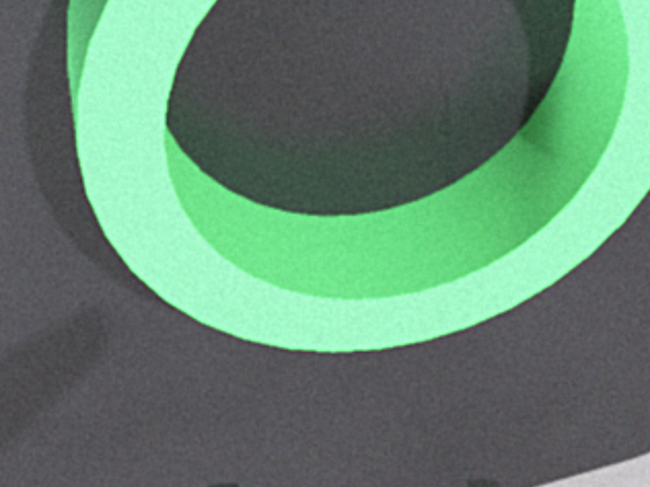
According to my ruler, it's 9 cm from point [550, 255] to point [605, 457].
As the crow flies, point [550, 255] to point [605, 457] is 9 cm.
